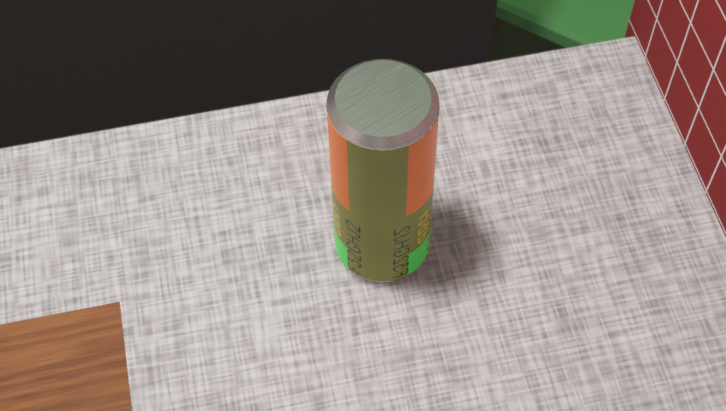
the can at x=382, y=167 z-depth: 21 inches
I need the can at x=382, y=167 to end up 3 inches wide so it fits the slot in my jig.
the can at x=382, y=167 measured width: 2 inches
